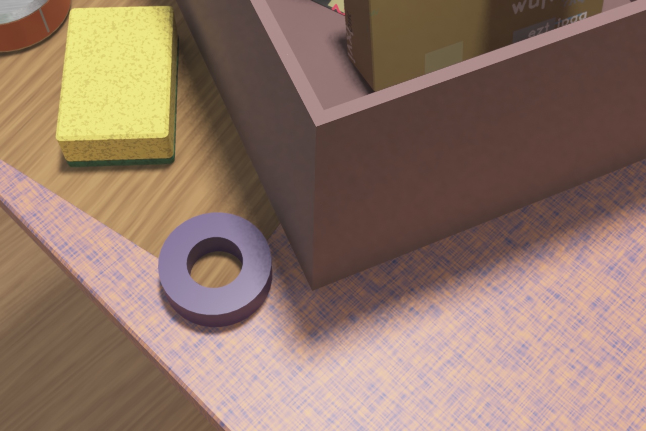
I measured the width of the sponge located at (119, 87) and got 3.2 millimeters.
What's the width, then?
About 70 millimeters, going by the photo. Is 3.2 millimeters a typo?

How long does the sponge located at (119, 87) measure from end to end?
I make the sponge located at (119, 87) about 105 millimeters.

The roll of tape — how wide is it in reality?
About 63 millimeters across.

